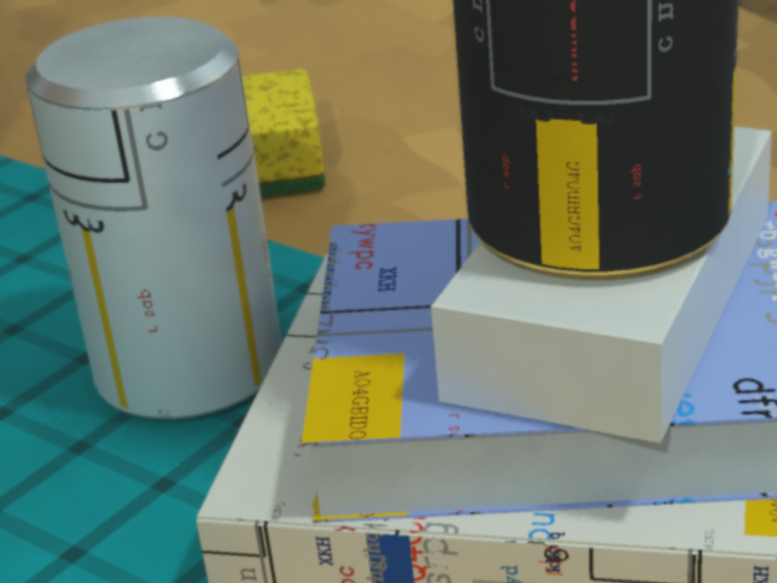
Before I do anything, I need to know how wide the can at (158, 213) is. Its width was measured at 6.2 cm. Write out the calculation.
Physical span = 6.2 cm (from the question)
So the width is 6.2 cm.
